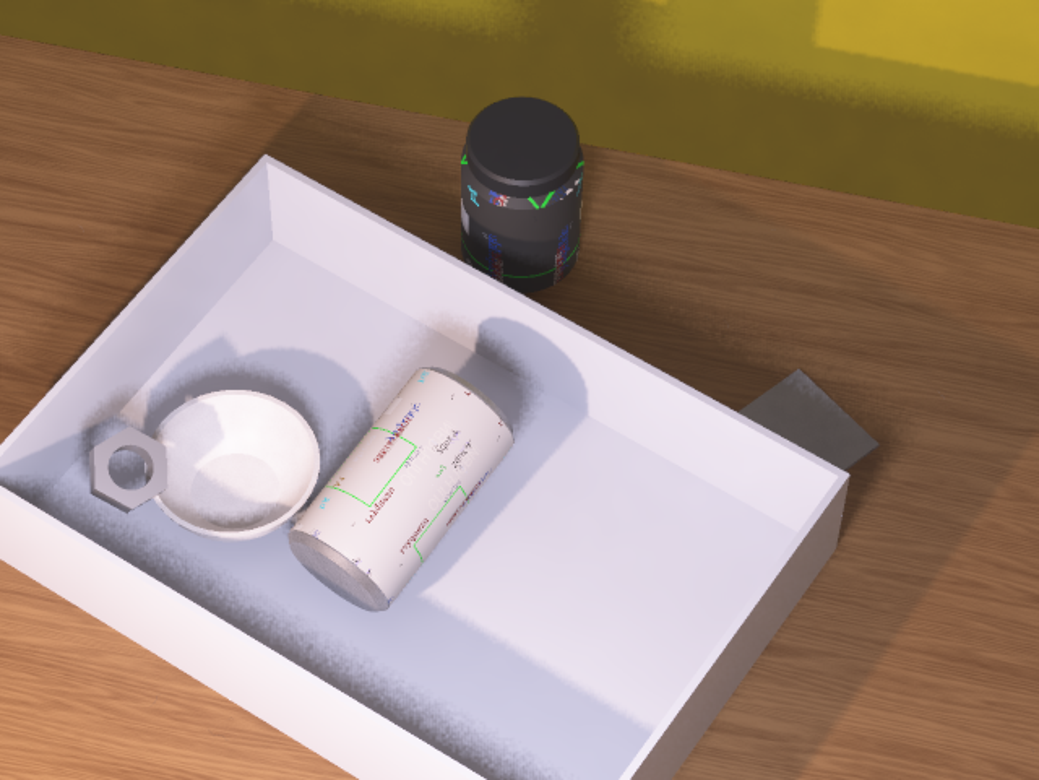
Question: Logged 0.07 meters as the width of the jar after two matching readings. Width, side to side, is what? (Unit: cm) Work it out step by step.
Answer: Actual span ≈ 7.0 cm (given)
Answer: 7.0 cm
